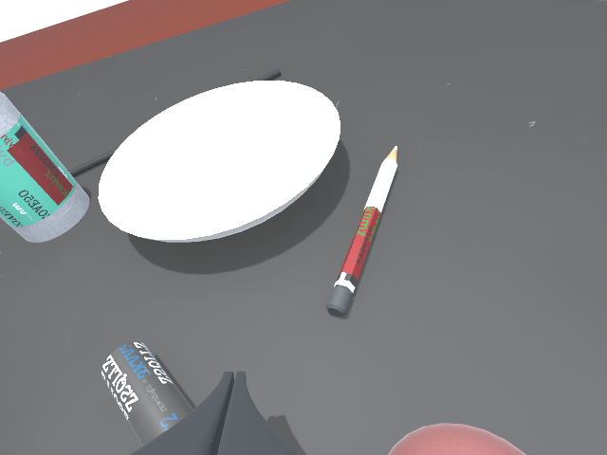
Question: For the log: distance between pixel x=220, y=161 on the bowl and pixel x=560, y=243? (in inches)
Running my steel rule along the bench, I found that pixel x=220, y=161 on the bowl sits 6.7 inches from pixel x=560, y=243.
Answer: It comes to 6.7 inches.

